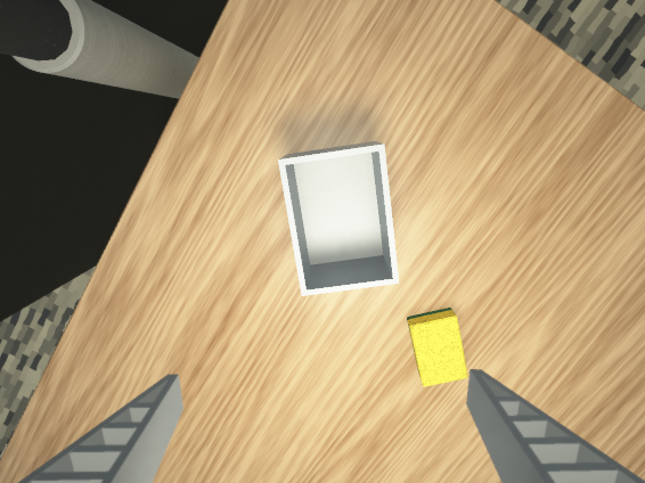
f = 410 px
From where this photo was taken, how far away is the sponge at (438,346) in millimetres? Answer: 492 mm
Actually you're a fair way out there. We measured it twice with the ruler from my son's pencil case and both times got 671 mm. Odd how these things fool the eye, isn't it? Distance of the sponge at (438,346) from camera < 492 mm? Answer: No
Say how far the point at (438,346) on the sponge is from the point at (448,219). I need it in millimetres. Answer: 210 mm
